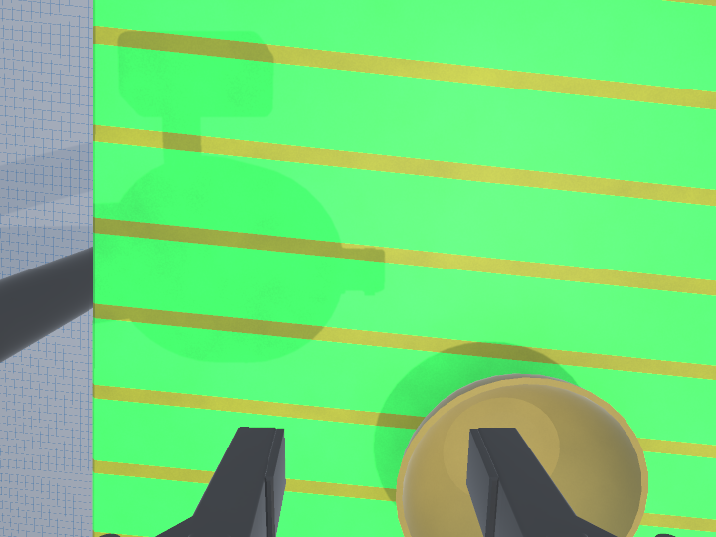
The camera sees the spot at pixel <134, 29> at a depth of 247 mm.
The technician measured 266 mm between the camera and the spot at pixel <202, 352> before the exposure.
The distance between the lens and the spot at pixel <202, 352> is 266 mm.
